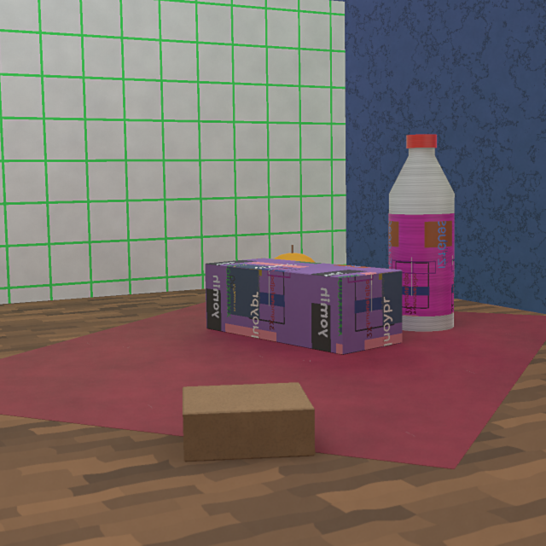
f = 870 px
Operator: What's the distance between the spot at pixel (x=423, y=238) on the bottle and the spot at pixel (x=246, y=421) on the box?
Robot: 0.437 meters
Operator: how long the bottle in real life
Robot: 0.195 meters
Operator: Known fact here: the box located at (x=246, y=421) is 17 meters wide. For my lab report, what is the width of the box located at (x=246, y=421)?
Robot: It looks closer to 0.072 meters, so I'd double-check that 17 meters.
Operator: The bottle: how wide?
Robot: 0.064 meters
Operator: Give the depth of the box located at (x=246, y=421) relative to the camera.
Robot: 0.478 meters
